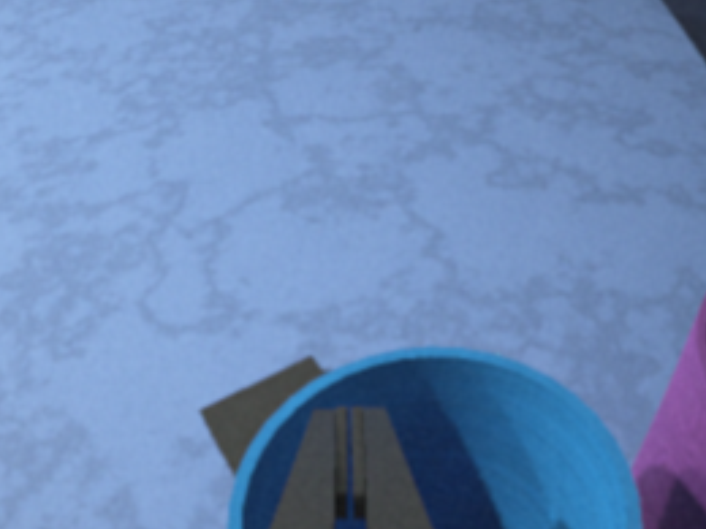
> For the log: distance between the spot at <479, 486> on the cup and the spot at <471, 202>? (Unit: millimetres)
194
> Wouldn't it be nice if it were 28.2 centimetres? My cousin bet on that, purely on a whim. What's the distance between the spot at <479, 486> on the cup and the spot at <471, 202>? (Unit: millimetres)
194
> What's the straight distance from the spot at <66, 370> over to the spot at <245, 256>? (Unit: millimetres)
102
